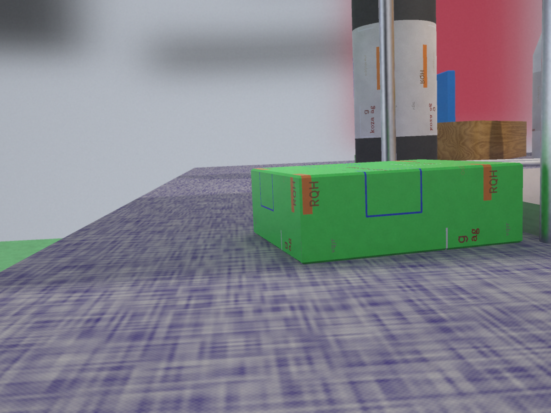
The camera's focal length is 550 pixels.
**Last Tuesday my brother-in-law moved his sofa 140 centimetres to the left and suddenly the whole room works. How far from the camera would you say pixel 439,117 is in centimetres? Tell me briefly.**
Pixel 439,117 is at a depth of 229 centimetres.

